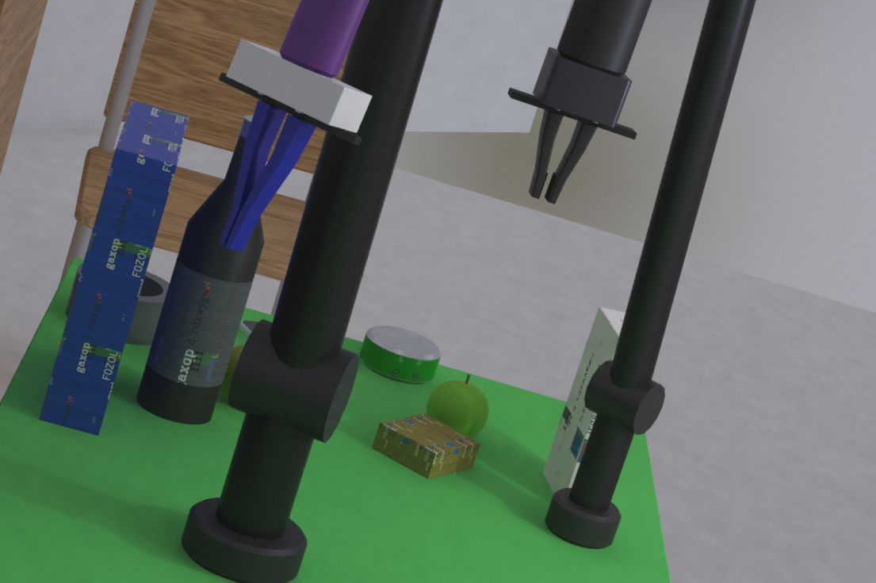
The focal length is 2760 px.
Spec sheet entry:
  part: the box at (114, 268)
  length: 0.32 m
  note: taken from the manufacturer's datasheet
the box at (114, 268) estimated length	0.32 m
